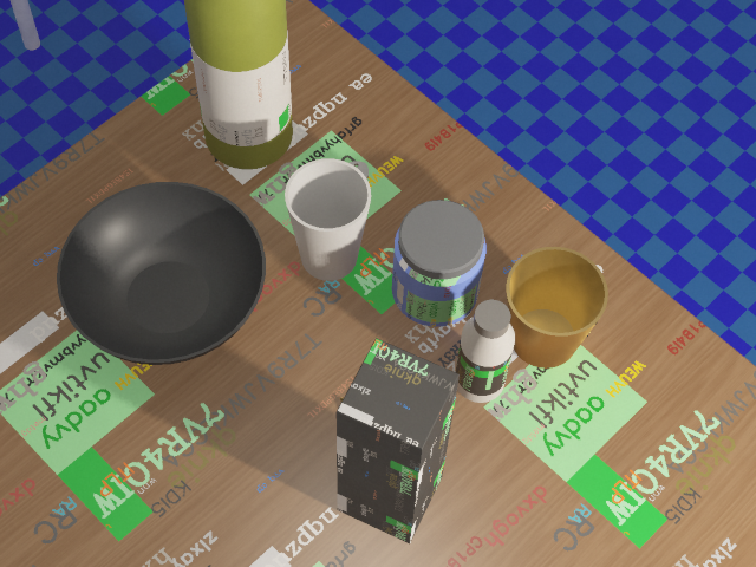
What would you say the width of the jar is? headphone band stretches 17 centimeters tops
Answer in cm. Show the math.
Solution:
Depth ≈ 121.6 cm
Endpoints: (394, 258), (482, 268)
Apparent span = √((482 − 394)² + (268 − 258)²) = 89 px
Focal length ≈ 1380 px
True span = depth × apparent span / focal length = 121.6 × 89 / 1380 = 7.8 cm
